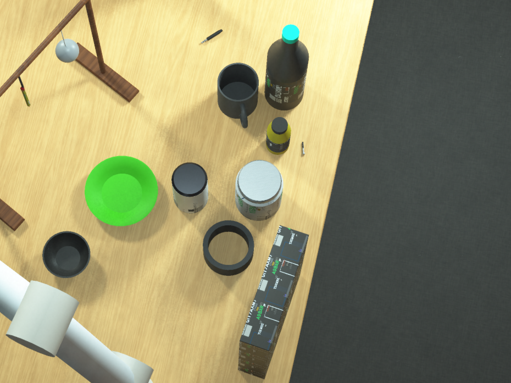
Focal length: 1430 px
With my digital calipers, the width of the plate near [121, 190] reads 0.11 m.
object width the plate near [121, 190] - 0.11 m
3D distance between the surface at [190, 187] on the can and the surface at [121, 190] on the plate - 0.14 m
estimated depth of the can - 2.08 m
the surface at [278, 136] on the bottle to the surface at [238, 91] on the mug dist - 0.13 m
